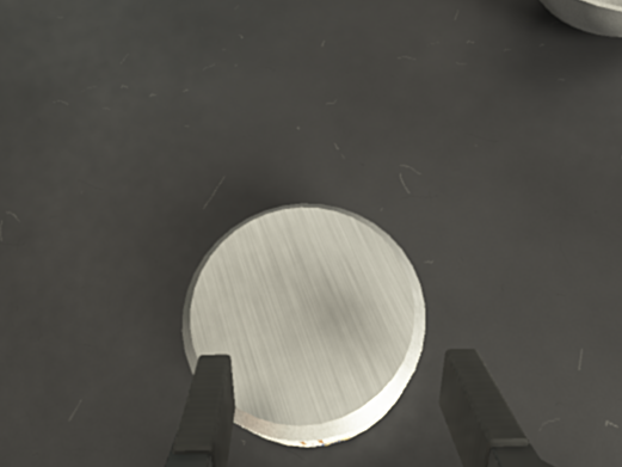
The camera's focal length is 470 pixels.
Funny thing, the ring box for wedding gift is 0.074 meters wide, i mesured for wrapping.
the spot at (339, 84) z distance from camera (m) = 0.253
